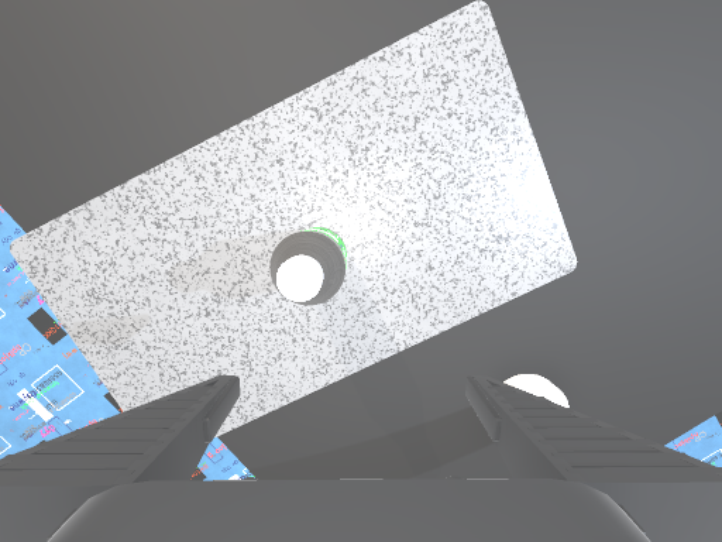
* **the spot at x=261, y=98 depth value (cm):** 30.6
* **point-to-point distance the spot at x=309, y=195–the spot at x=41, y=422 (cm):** 156.5
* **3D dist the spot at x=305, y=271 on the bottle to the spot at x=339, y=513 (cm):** 16.5
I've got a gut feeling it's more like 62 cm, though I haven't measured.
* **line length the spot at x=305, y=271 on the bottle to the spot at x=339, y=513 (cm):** 16.5
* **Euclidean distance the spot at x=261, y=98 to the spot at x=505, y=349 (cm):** 38.7
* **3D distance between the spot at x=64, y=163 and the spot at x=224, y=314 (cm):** 22.1
